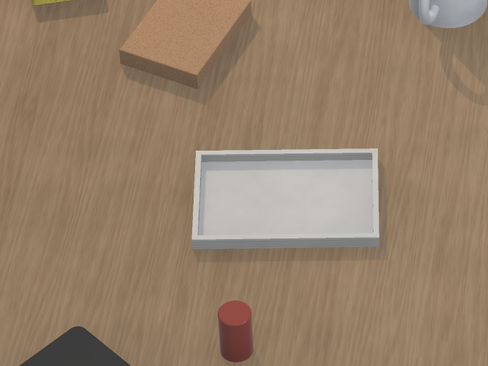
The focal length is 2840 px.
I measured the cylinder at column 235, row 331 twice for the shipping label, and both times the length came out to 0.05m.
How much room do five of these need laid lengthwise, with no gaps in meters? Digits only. 0.25
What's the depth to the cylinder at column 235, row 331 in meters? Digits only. 2.19
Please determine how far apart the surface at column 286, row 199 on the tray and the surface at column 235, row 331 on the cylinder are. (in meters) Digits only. 0.18
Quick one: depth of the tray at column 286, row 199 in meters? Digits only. 2.34
